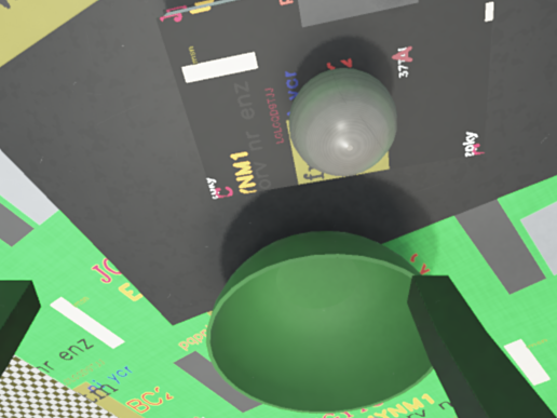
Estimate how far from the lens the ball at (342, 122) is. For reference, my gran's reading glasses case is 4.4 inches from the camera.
8.6 inches
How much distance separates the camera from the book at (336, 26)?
9.6 inches
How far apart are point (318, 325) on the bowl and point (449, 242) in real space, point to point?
5 inches
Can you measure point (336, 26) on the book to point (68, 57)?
6.3 inches
